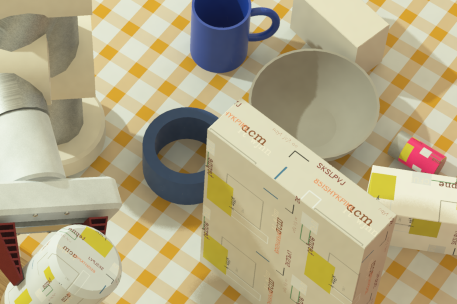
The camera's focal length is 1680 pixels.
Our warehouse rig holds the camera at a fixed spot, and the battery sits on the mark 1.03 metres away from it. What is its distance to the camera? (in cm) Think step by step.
Distance ≈ 103.0 cm (your figure)
No estimate is needed, so the answer is 103.0 cm.
